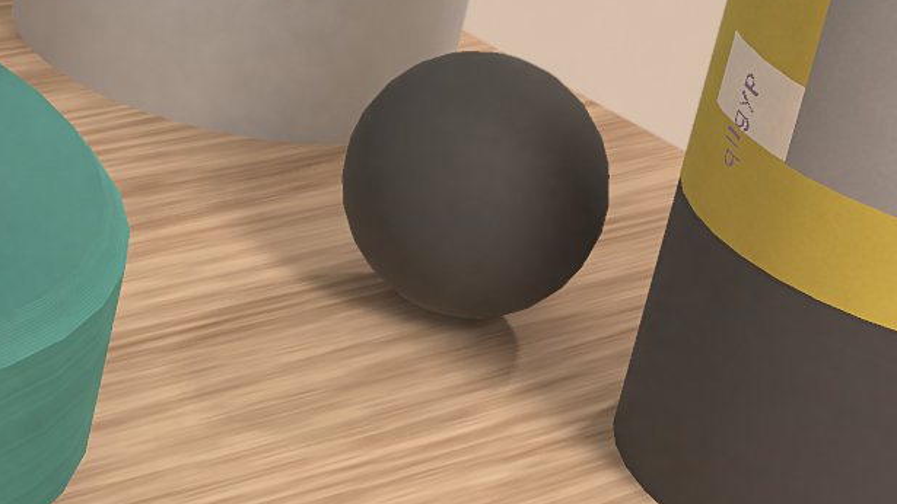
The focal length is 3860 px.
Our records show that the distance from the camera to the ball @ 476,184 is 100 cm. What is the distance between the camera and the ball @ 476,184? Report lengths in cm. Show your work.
Depth: about 100.0 cm, as given
There's nothing to calculate: the depth is 100.0 cm.
